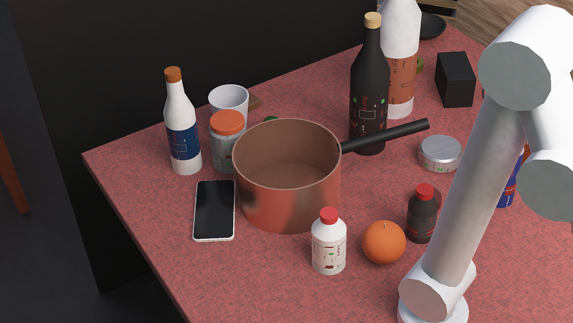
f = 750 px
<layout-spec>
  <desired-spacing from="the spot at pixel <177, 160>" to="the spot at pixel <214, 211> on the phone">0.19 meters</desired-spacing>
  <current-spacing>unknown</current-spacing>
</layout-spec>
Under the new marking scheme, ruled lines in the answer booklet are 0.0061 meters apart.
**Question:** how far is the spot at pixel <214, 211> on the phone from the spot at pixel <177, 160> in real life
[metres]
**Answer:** Taking depth into account, the spot at pixel <214, 211> on the phone and the spot at pixel <177, 160> are 0.14 meters apart.

